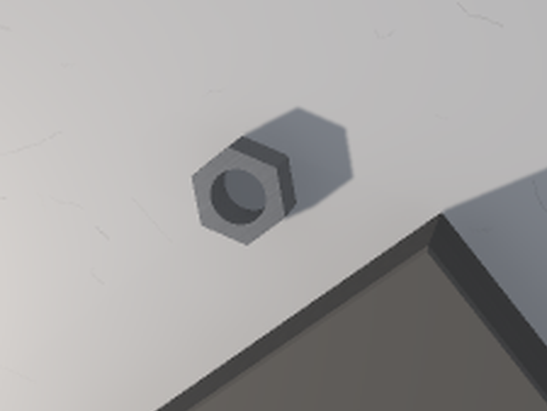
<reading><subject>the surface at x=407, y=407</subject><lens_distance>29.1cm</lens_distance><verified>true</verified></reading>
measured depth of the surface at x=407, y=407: 29.1cm
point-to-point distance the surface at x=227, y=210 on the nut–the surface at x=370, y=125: 4.7cm
